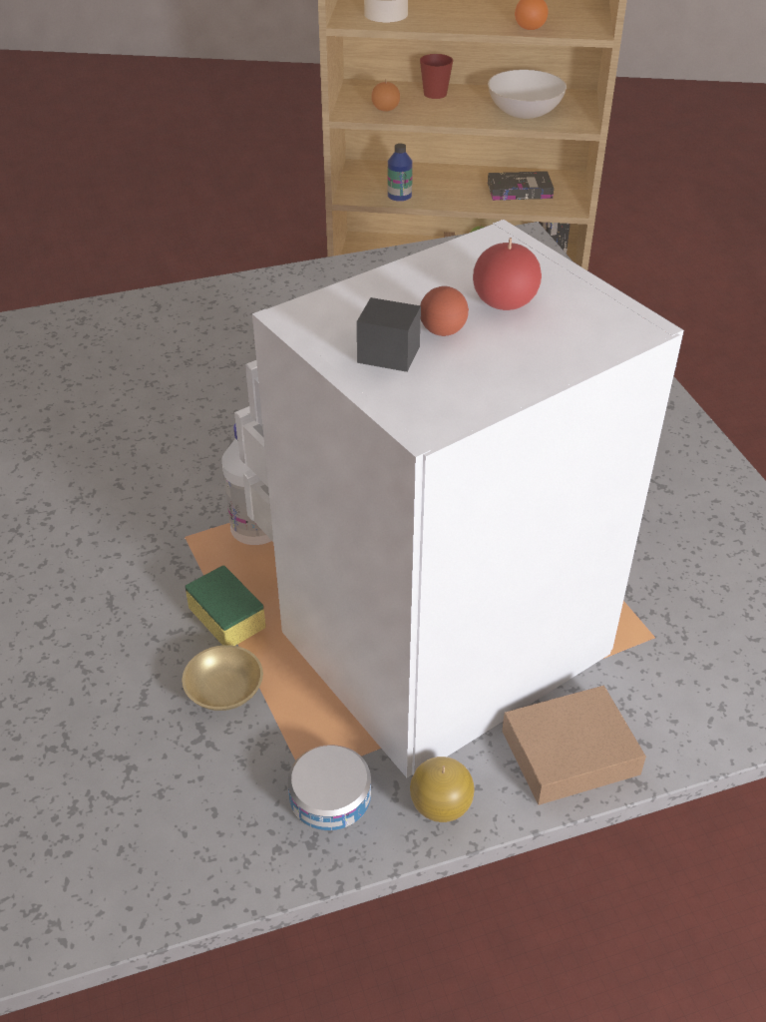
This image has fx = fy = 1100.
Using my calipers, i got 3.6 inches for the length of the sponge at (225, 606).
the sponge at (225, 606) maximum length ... 3.6 inches
